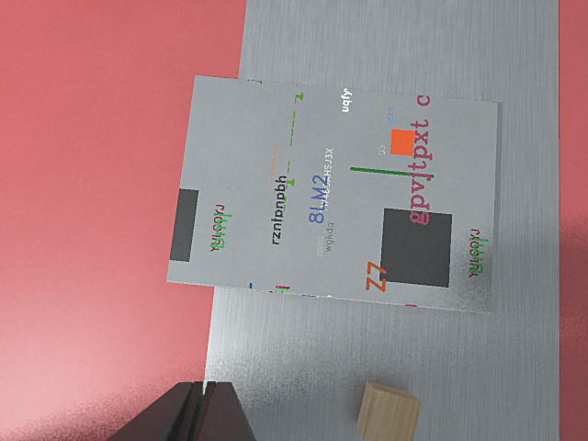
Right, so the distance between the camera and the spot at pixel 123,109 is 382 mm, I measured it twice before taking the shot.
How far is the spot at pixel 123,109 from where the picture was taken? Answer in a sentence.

It's 382 mm away.

